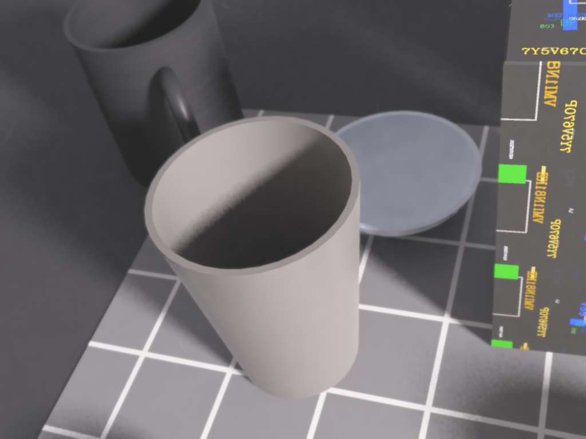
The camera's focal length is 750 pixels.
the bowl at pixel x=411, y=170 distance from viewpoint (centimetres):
43
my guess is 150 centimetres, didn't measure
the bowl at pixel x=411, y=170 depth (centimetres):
43
